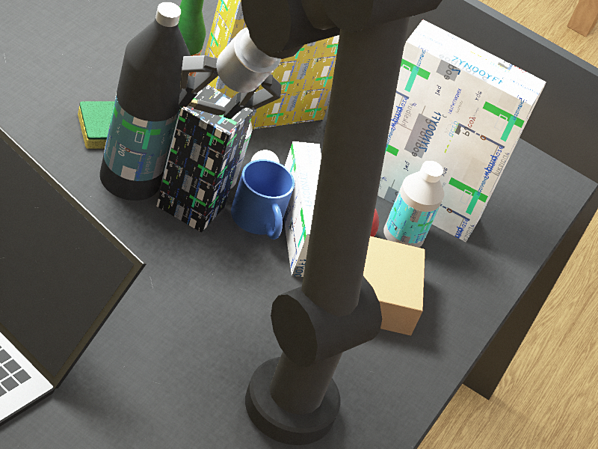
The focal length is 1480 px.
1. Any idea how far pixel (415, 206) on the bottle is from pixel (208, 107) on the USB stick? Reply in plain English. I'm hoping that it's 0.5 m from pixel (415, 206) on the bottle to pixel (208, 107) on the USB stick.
Straight-line distance, pixel (415, 206) on the bottle to pixel (208, 107) on the USB stick: 0.38 m.
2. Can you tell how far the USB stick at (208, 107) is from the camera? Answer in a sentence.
Along the camera's viewing axis, the USB stick at (208, 107) is 1.84 m out.
